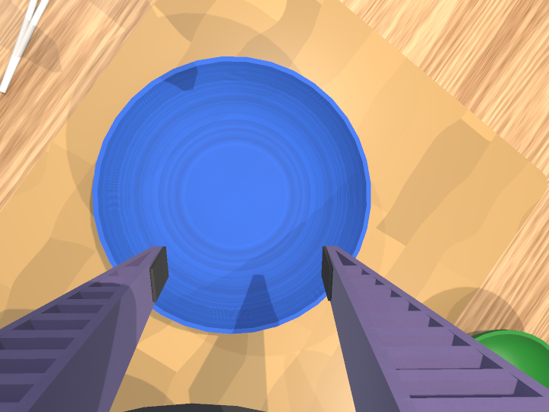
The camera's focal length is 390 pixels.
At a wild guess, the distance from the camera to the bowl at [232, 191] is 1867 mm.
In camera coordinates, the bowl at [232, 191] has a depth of 280 mm.
